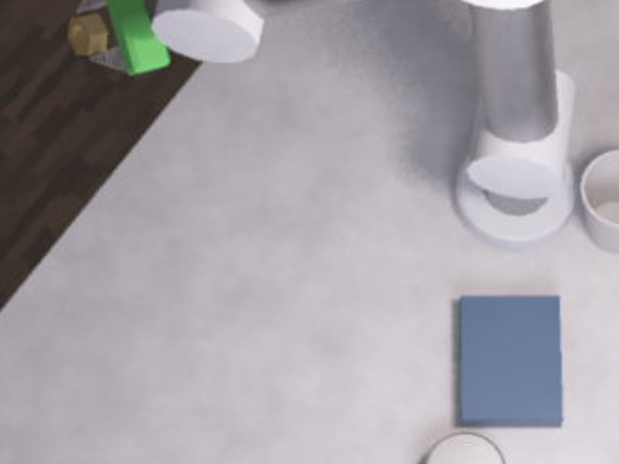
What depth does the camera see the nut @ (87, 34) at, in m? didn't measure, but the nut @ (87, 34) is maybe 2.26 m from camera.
2.16

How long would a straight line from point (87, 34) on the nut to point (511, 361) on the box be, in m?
0.55

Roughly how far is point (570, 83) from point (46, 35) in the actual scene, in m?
1.46

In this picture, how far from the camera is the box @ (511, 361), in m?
2.25

